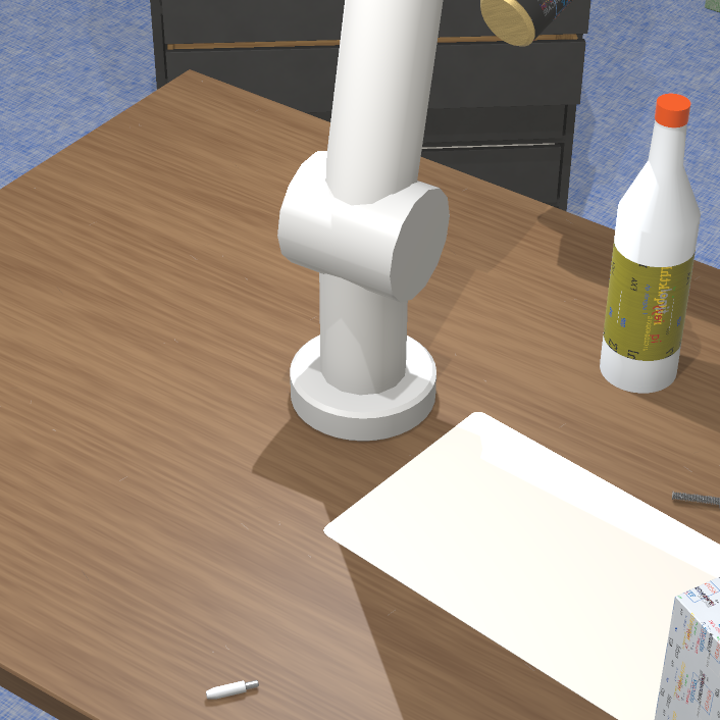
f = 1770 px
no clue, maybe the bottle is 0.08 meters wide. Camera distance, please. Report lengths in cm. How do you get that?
Physical size ~ 7.4 cm
Endpoints: (615, 237), (695, 249)
Size in pixels = sqrt((695 - 615)**2 + (249 - 237)**2) = 81 px
Depth = focal length * physical size / size in pixels = 1770 * 7.4 / 81 = 161.7 cm
